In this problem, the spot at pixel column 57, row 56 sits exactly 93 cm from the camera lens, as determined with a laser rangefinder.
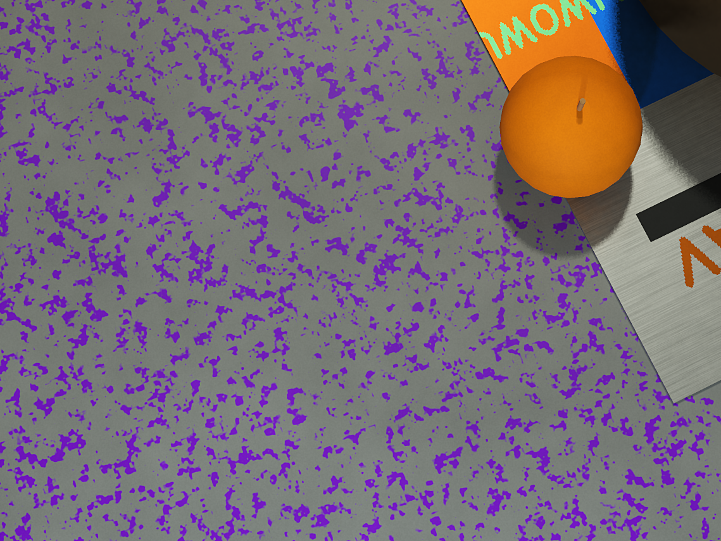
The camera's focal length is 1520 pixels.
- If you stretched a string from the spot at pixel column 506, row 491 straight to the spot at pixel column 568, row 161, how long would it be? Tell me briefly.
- Straight line: 19.3 cm.
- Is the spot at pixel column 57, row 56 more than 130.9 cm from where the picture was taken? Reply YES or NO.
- NO.
